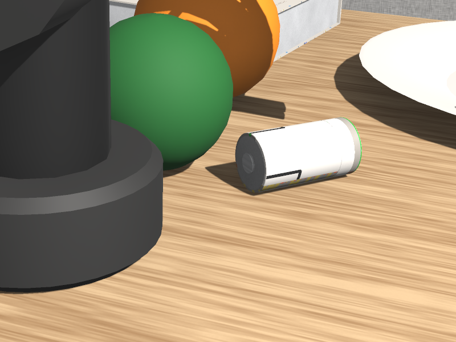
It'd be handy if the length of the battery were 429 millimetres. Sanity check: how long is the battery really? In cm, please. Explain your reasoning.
Depth ≈ 38.5 cm
Endpoints: (236, 165), (360, 140)
Apparent size = √((360 - 236)² + (165 - 140)²) = 126 px
Focal length ≈ 880 px
Actual size = depth · apparent size / focal length = 38.5 · 126 / 880 = 5.5 cm
